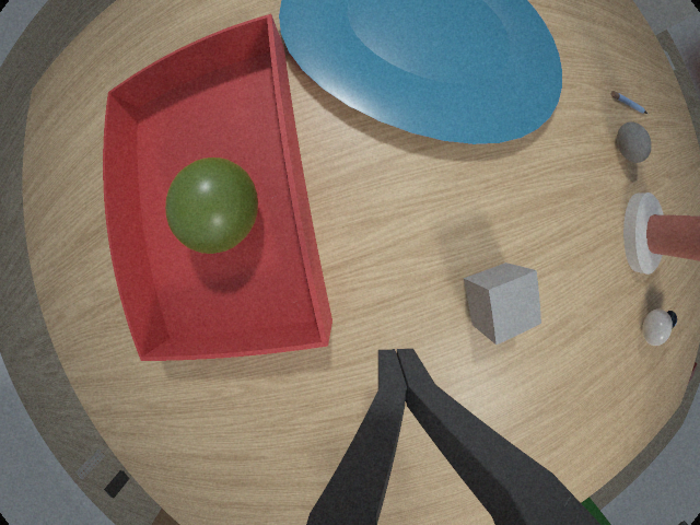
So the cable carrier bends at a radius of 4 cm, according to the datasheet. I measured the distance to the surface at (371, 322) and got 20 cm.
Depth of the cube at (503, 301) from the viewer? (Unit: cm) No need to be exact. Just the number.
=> 16
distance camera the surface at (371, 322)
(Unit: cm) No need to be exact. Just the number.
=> 20
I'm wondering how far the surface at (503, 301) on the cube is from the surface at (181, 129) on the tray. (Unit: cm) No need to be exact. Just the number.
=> 28
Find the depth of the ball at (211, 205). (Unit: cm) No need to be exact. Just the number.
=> 13
